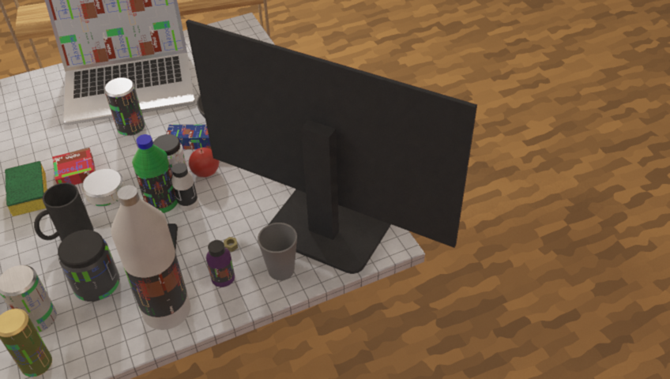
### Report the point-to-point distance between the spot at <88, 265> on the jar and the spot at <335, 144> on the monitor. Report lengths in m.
About 0.48 m.

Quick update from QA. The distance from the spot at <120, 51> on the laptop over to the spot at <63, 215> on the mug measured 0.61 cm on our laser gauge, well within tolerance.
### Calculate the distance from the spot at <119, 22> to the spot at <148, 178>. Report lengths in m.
About 0.58 m.

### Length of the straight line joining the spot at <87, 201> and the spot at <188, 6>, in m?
About 1.05 m.

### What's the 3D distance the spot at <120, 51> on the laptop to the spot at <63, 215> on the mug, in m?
It looks closer to 0.61 m, so I'd double-check that 0.61 cm.

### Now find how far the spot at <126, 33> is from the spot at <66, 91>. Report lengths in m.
About 0.21 m.

